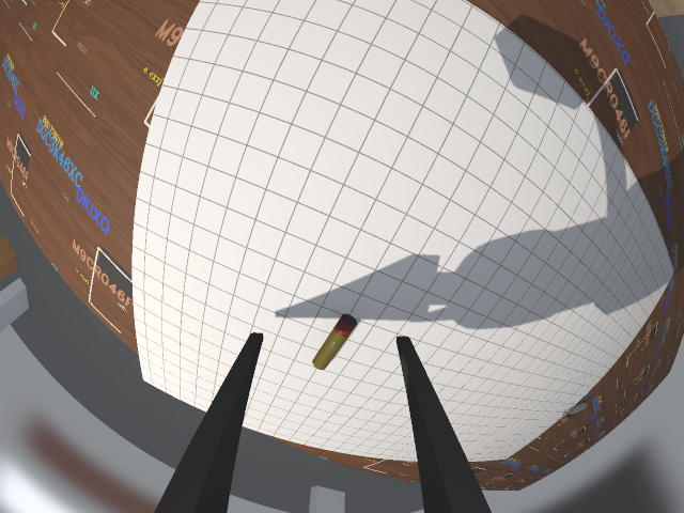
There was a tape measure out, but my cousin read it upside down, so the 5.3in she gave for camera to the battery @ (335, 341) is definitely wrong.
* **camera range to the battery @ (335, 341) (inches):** 6
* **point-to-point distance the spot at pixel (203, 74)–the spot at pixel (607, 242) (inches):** 11.4
